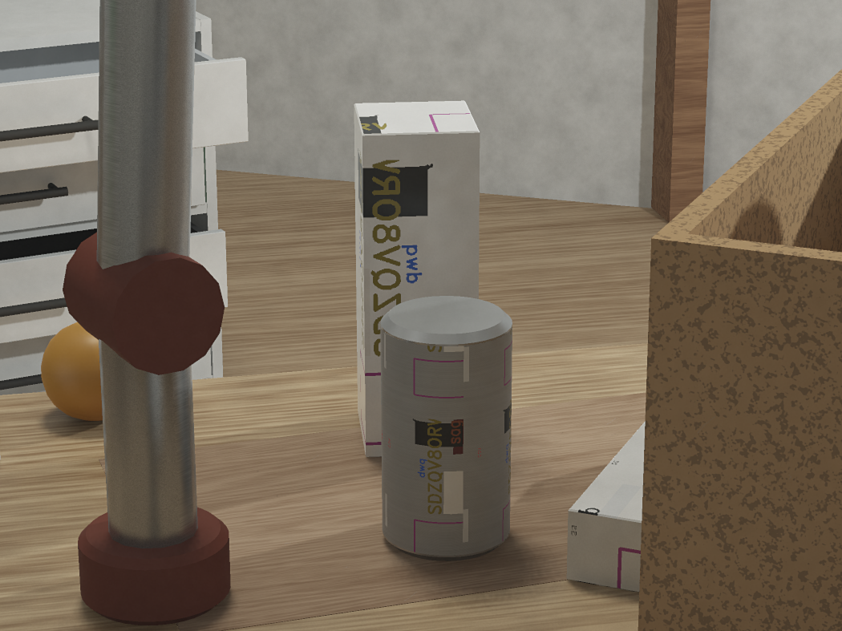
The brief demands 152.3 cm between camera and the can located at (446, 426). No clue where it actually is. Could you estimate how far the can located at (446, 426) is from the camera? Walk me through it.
True size: about 13.3 cm
Edge pixels: (446, 296), (446, 560)
Size in the image = 560 - 296 = 264 px
Focal length: about 2210 px
Depth = focal length * true size / size in the image = 2210 * 13.3 / 264 = 111.3 cm
